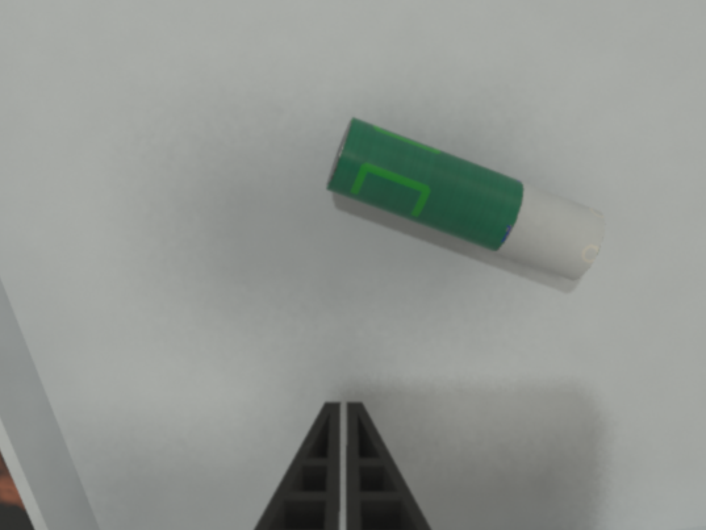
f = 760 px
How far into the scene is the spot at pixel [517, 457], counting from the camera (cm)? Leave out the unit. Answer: 22.3
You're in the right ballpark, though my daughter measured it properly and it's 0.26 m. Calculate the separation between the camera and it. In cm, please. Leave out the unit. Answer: 26
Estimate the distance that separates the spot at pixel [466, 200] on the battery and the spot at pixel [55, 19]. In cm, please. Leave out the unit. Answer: 12.2
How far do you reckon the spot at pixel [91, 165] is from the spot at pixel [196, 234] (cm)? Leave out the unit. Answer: 3.7
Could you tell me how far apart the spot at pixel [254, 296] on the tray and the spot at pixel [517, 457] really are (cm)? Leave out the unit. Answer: 10.5
